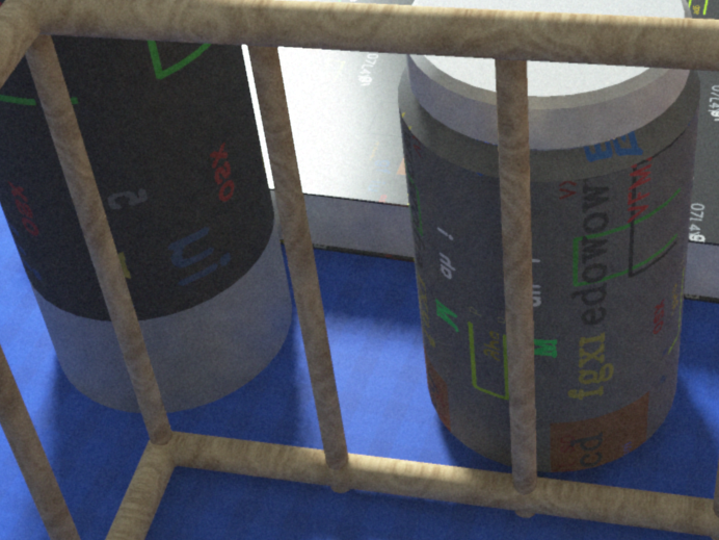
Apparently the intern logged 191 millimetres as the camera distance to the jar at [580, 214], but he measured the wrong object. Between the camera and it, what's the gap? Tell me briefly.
Roughly 302 millimetres.
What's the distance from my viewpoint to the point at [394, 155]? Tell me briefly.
Depth: 441 millimetres.
